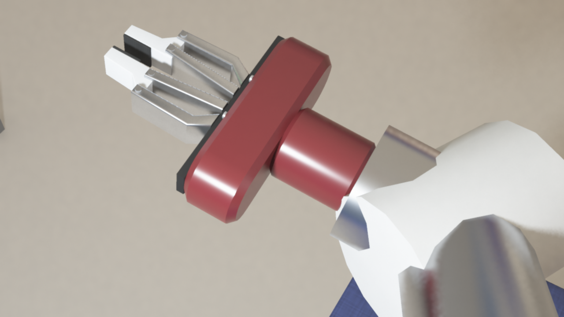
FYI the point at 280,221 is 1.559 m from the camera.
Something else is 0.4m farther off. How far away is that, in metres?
1.959m

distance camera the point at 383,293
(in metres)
0.464m

